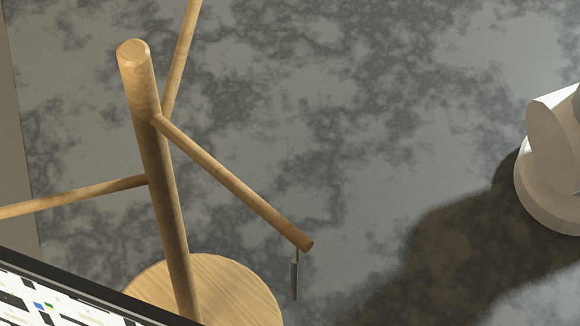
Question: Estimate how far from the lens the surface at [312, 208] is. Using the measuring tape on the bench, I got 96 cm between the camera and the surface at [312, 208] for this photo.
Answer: 96 cm.

